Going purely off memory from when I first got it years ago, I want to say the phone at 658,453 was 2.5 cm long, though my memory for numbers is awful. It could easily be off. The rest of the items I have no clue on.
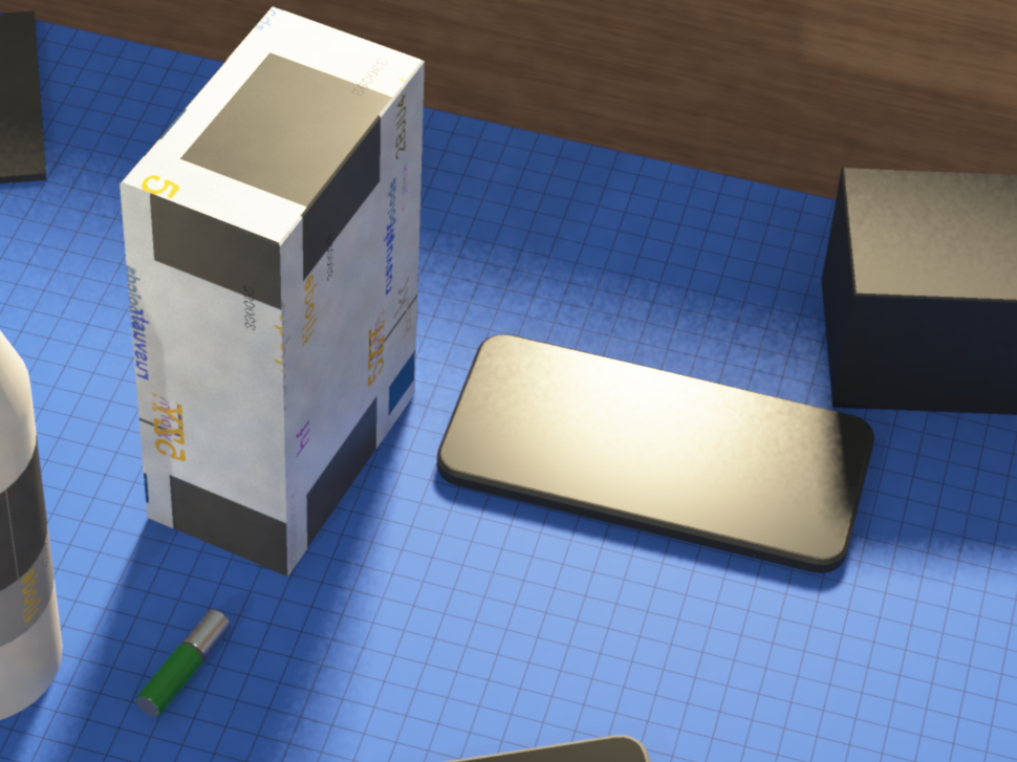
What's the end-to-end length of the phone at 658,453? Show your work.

Distance ≈ 103.4 cm
Endpoints: (457, 402), (859, 500)
Apparent span = √((859 − 457)² + (500 − 402)²) = 414 px
Focal length ≈ 2750 px
Real span = distance × apparent span ÷ focal length = 103.4 × 414 ÷ 2750 = 15.6 cm
